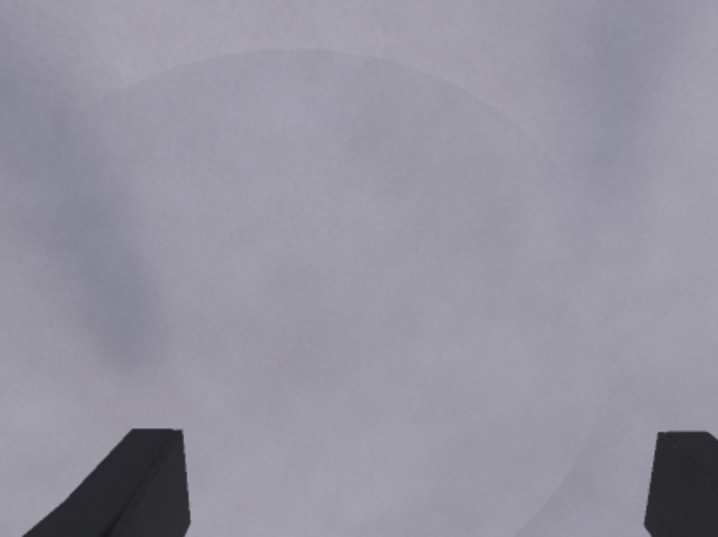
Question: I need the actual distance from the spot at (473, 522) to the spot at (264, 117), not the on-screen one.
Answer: about 0.112 metres

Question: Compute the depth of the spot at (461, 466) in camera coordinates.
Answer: about 0.131 metres

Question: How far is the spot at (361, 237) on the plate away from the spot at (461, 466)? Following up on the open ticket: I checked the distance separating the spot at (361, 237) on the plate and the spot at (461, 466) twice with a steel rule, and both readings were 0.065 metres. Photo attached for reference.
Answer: 0.065 metres

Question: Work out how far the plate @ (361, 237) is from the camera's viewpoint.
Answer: about 0.106 metres

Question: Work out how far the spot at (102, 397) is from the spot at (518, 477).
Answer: about 0.1 metres

